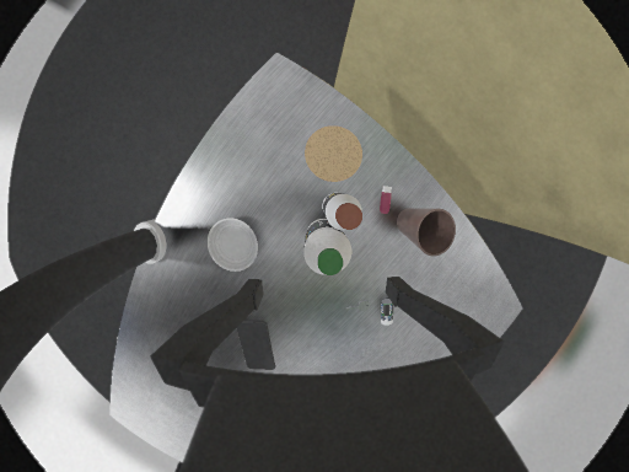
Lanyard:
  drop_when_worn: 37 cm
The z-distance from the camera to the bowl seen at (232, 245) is 38.9 cm.
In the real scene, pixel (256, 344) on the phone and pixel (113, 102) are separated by 192.5 cm, point to point.
